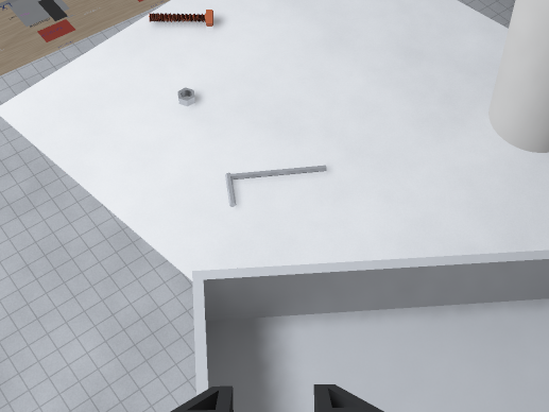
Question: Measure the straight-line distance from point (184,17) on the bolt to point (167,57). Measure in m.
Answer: 0.033 m

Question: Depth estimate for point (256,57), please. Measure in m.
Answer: 0.475 m

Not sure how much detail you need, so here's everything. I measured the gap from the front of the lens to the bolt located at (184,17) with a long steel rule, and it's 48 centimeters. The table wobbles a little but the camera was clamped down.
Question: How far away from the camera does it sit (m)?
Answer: 0.48 m

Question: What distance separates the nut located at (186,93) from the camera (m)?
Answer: 0.447 m

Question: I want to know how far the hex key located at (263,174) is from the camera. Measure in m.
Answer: 0.414 m

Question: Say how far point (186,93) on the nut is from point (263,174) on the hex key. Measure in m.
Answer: 0.075 m

